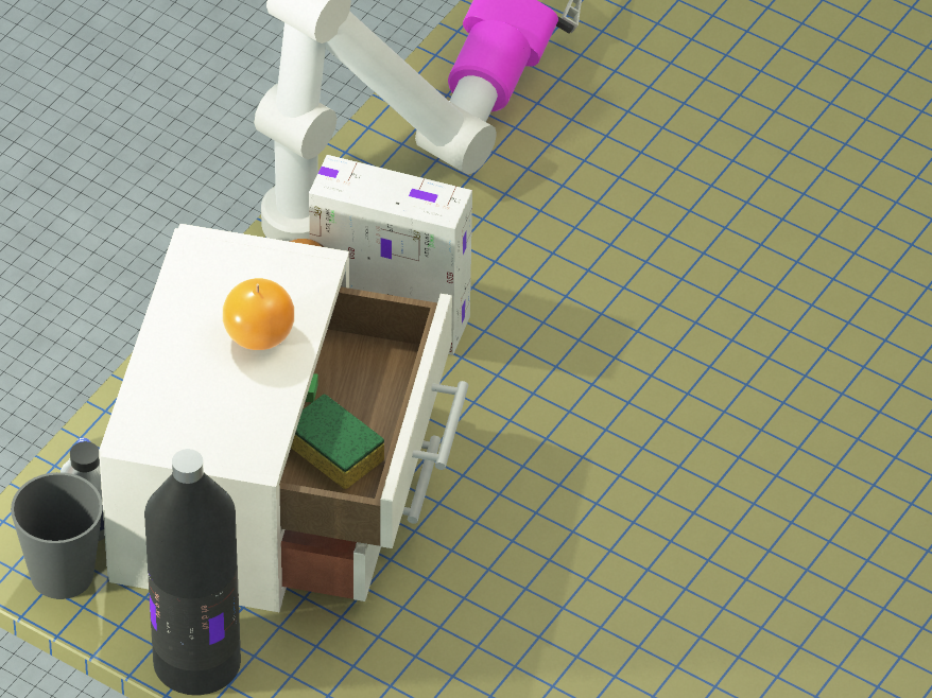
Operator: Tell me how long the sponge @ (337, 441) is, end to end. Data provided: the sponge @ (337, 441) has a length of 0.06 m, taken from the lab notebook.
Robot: The stated value is 0.06 m.
